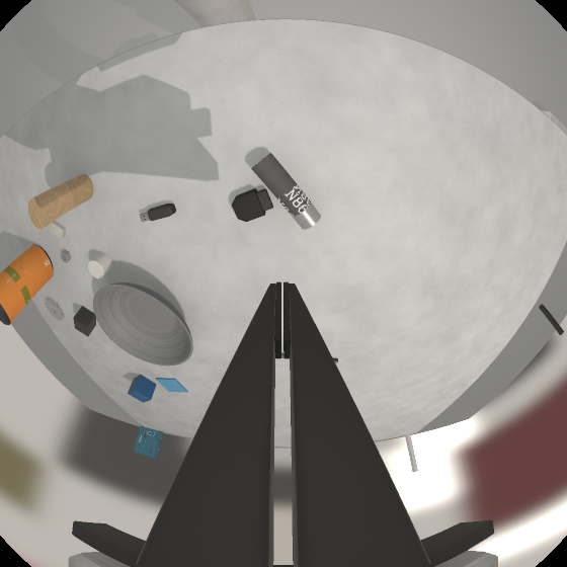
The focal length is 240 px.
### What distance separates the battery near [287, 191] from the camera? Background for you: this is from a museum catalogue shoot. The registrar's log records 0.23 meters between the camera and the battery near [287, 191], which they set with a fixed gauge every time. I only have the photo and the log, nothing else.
0.23 meters

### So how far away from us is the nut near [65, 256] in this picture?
0.293 meters

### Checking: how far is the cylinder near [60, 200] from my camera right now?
0.181 meters

